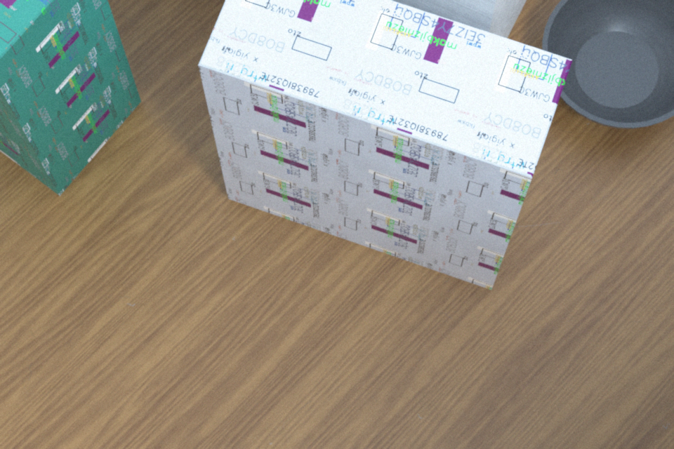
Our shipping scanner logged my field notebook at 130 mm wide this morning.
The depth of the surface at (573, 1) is 904 mm.
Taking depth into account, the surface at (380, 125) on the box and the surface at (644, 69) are 274 mm apart.
